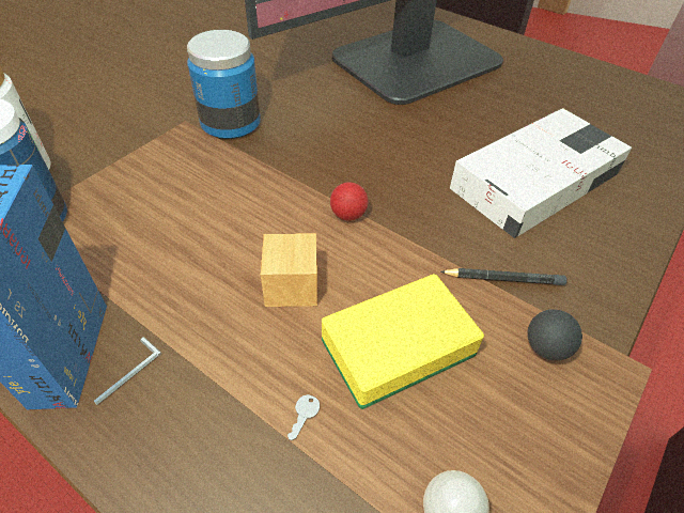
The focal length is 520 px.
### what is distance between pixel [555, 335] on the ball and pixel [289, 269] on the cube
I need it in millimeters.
224 millimetres

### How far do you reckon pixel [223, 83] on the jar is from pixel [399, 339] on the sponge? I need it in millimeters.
354 millimetres

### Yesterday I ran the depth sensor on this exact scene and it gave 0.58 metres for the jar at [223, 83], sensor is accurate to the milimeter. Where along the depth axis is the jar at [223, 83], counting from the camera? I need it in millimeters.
580 millimetres

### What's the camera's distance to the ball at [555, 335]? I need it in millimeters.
417 millimetres

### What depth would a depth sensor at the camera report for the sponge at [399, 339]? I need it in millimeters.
417 millimetres

